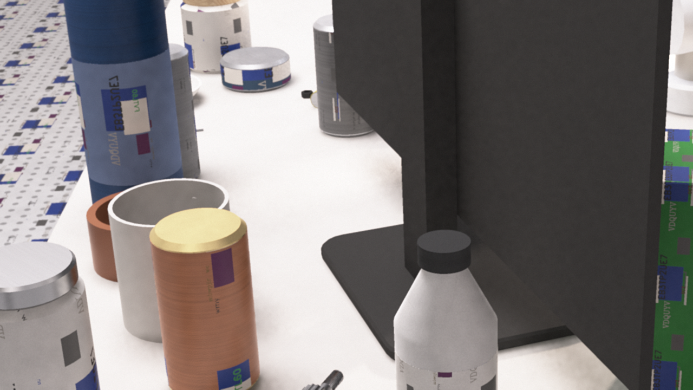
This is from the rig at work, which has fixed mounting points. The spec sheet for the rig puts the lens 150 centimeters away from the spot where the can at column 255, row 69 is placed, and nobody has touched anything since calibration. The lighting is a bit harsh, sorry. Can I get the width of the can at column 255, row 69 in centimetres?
8.5 centimeters
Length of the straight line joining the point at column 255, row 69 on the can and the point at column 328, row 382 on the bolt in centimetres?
70.3 centimeters
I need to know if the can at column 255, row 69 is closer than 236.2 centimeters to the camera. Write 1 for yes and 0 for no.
1
